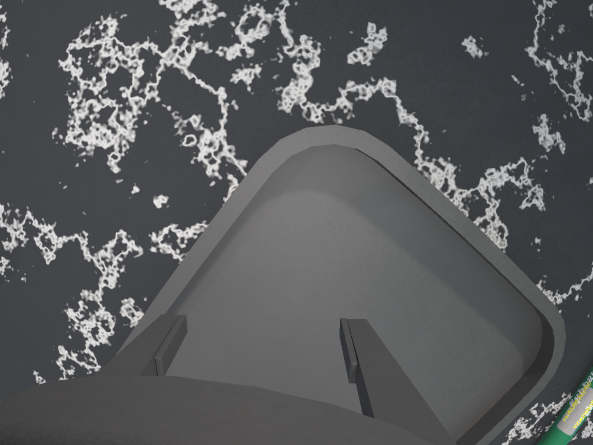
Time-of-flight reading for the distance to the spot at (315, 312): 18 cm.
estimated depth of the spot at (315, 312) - 18 cm
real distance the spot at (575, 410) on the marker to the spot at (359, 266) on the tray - 16 cm
